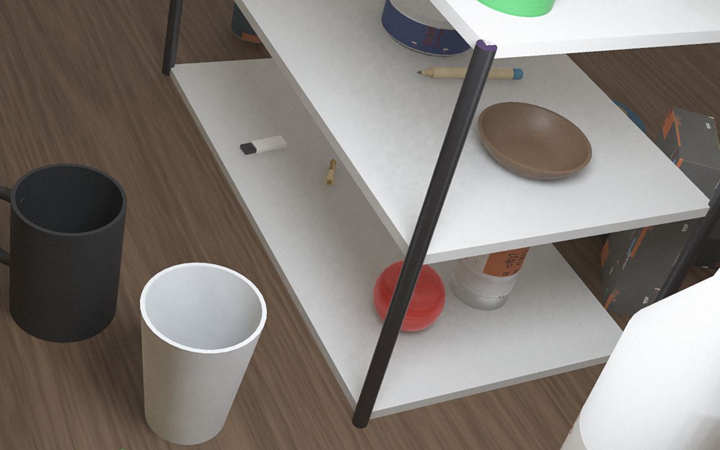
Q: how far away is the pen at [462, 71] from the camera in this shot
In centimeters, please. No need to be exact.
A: 91 cm
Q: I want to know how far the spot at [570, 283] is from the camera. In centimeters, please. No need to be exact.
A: 100 cm
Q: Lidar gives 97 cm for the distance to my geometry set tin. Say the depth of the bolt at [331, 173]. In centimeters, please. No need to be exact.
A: 104 cm
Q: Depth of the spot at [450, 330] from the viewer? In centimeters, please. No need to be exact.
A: 92 cm
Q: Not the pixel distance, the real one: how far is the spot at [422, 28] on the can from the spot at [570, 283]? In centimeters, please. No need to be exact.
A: 28 cm
